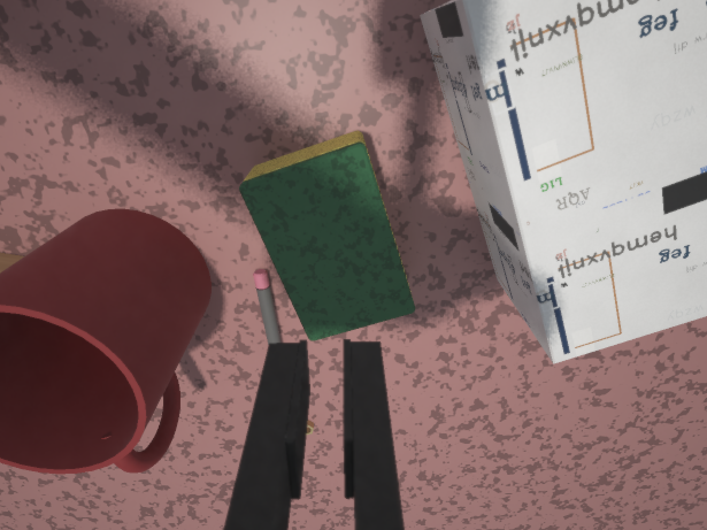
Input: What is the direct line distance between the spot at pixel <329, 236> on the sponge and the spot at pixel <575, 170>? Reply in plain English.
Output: The direct distance between the spot at pixel <329, 236> on the sponge and the spot at pixel <575, 170> works out to 107 millimeters.
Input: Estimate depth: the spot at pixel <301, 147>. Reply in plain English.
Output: The range from the camera to the spot at pixel <301, 147> is 223 millimeters.
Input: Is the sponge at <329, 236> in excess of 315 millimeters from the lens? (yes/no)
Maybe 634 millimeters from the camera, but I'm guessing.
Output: No.
